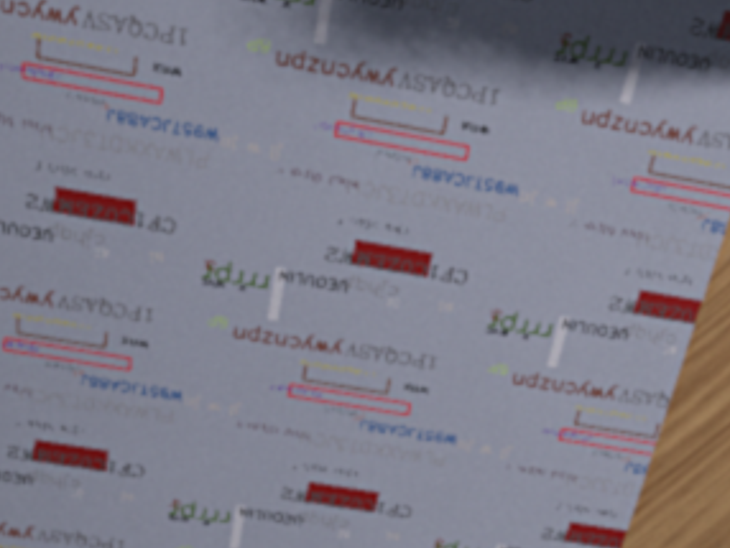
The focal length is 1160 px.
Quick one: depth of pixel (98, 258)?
334 mm.
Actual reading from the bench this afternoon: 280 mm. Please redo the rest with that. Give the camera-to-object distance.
280 mm.
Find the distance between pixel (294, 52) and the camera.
256 mm.
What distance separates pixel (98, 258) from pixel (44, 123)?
35 mm.
